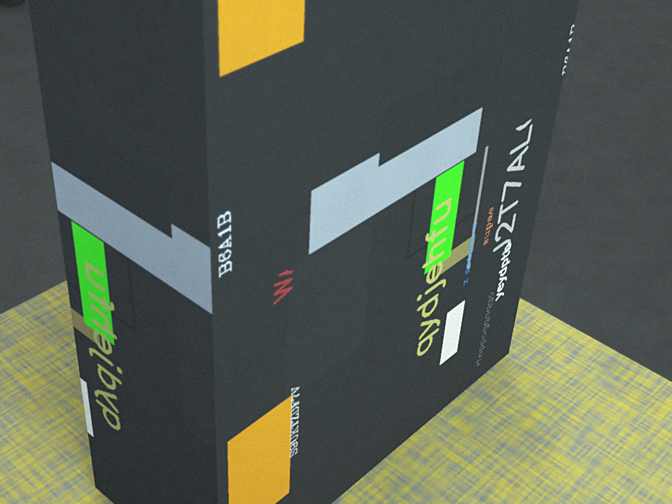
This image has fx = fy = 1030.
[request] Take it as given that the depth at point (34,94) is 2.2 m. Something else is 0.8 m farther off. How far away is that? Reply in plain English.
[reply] It works out to 3 m.
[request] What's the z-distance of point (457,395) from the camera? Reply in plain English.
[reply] It's 0.362 m away.
